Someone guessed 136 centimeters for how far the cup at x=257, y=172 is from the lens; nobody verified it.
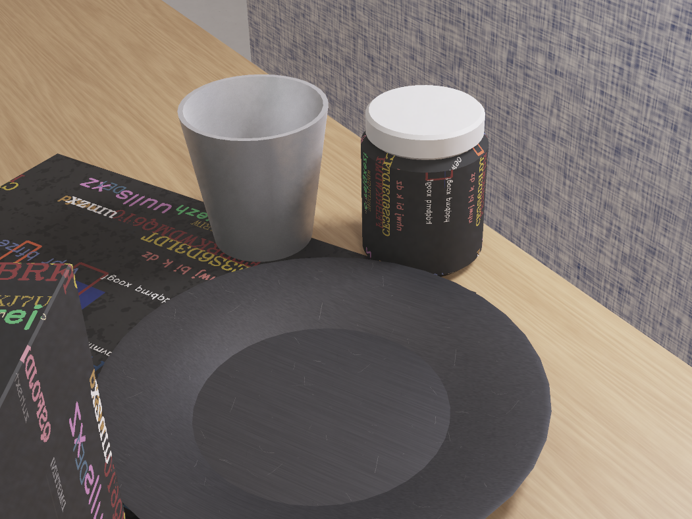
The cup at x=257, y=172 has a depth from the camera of 57.4 centimeters.
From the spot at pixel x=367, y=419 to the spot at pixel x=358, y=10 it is 81.9 centimeters.
